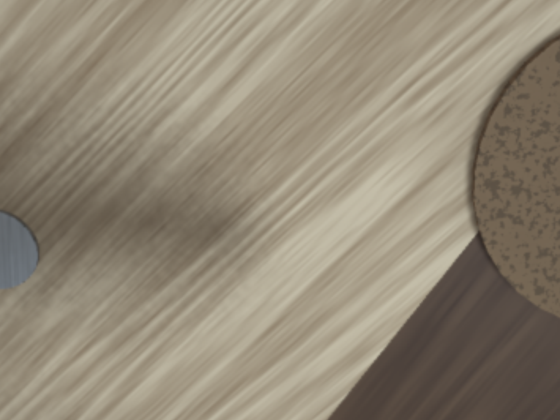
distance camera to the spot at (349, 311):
24 centimetres
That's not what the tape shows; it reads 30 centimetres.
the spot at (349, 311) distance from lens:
30 centimetres
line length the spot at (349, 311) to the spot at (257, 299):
3 centimetres
